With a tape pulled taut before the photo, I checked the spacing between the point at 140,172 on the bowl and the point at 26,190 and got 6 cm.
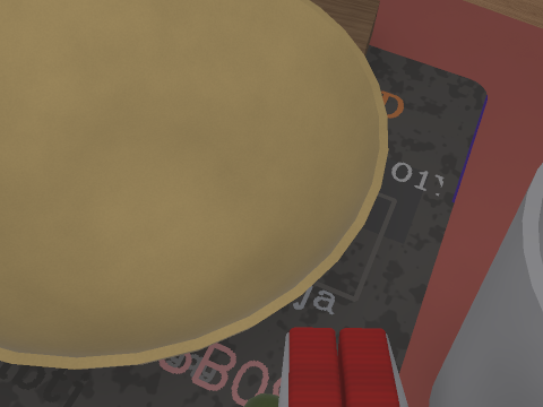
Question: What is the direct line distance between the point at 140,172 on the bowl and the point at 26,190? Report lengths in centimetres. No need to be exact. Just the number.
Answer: 6

